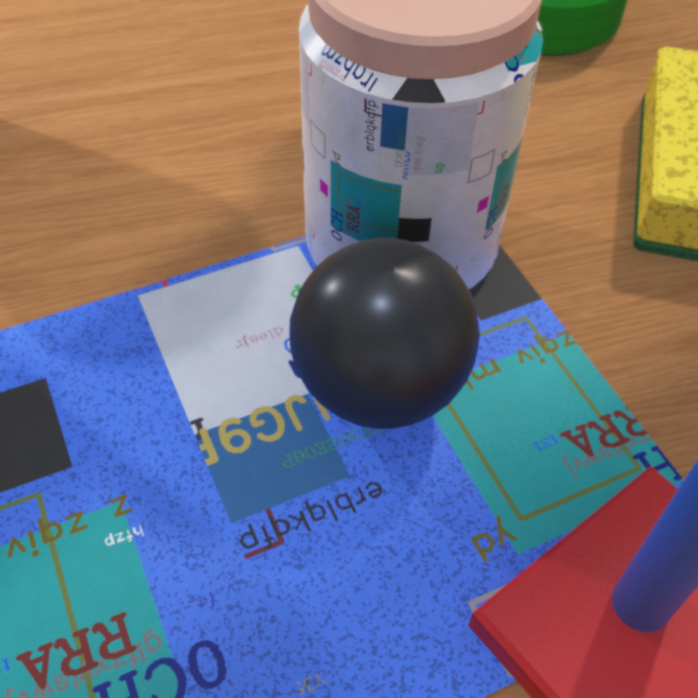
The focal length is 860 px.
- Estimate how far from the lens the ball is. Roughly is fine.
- The ball is at a depth of 27 centimetres.
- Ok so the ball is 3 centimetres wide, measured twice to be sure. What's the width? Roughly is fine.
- The true width of the ball is 3 centimetres.
